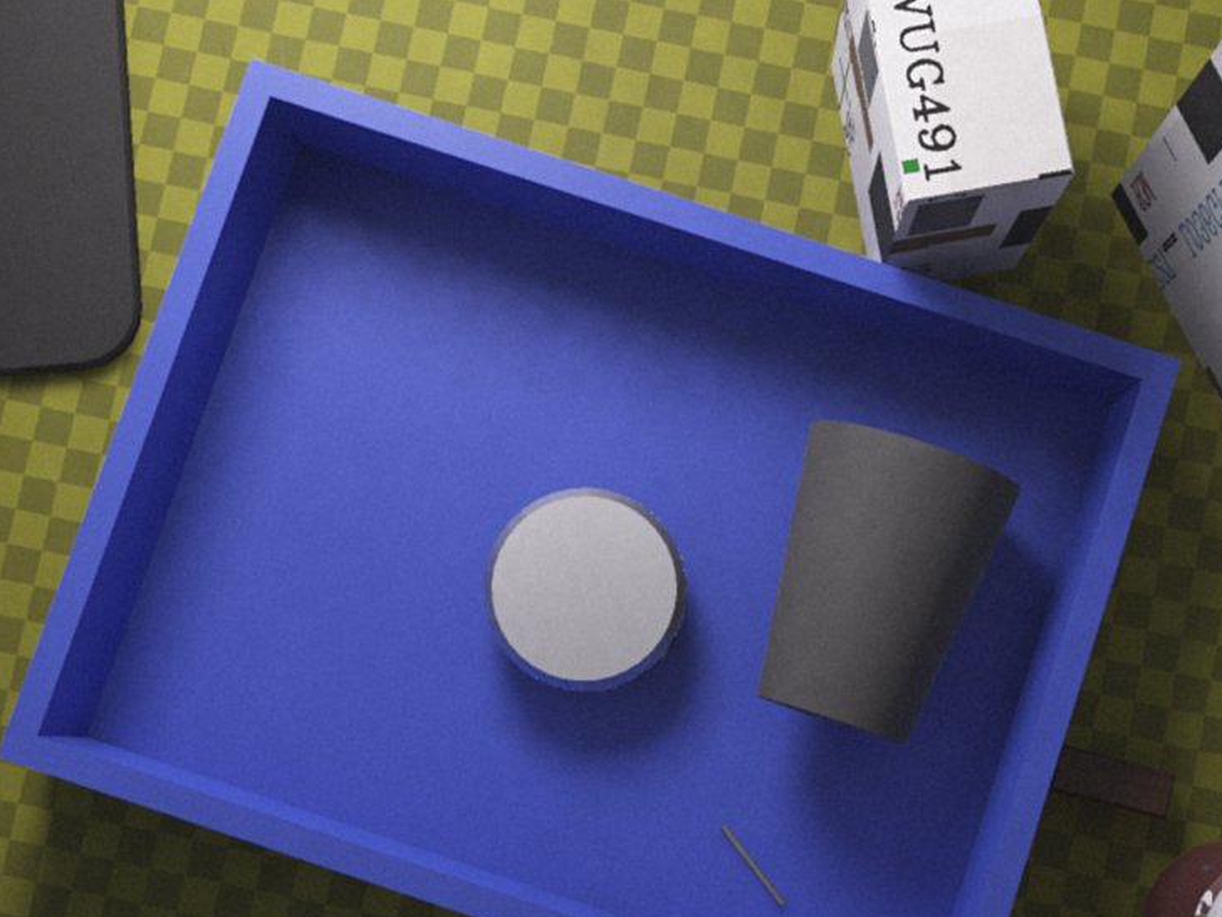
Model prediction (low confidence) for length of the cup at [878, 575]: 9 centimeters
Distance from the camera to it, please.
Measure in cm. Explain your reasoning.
True span ≈ 11.6 cm
Endpoints: (827, 721), (920, 442)
Span in the image = √((920 − 827)² + (721 − 442)²) = 294 px
Focal length ≈ 2240 px
Distance = focal length × true span ÷ span in the image = 2240 × 11.6 ÷ 294 = 88.4 cm
